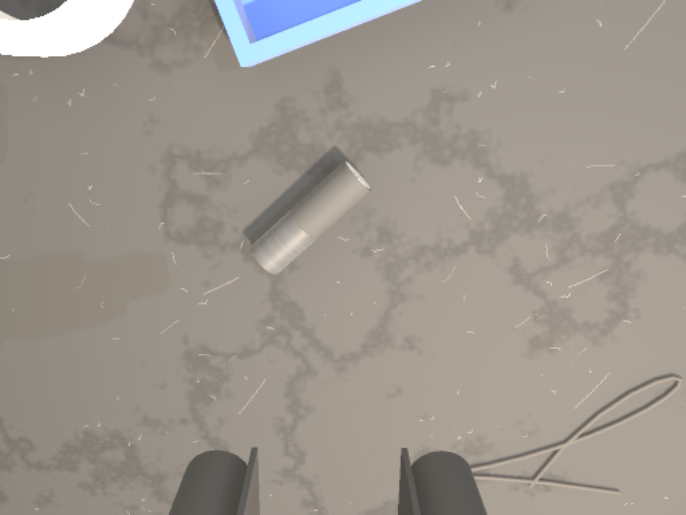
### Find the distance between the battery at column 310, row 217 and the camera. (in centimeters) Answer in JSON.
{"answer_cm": 29.1}

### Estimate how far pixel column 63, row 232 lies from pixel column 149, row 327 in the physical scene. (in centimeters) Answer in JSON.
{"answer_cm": 7.2}

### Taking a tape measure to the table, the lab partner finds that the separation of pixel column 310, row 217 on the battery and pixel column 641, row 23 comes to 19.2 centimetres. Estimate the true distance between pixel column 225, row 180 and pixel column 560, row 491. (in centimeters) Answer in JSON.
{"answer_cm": 29.8}

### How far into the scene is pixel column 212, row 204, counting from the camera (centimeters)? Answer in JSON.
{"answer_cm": 30.9}

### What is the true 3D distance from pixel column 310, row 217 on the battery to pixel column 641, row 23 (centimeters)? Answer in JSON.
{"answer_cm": 19.2}

